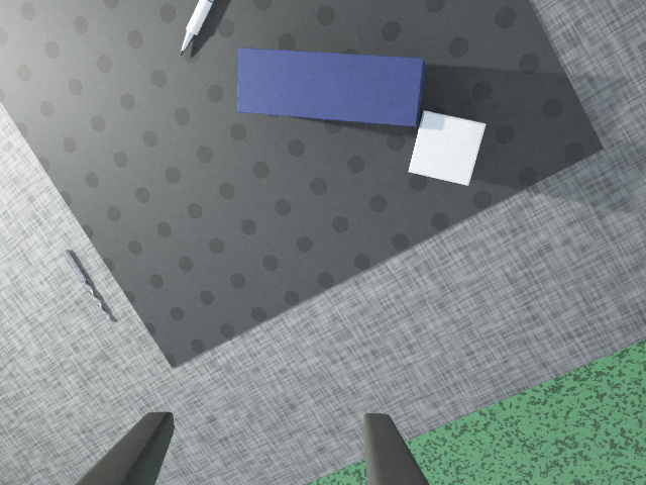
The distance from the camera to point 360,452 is 42.8 cm.
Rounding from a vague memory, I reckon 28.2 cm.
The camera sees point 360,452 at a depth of 42.8 cm.
